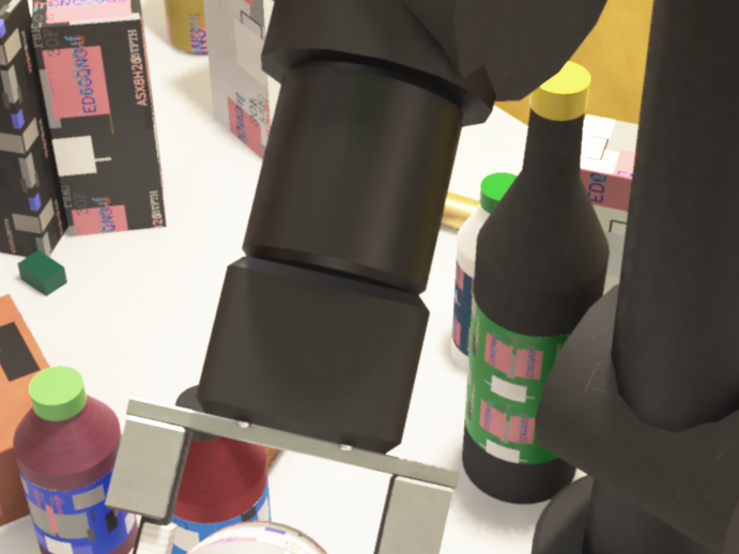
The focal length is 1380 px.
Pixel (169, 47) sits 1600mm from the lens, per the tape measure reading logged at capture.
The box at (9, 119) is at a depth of 1213mm.
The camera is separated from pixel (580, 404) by 883mm.
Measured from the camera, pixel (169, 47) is 1600mm away.
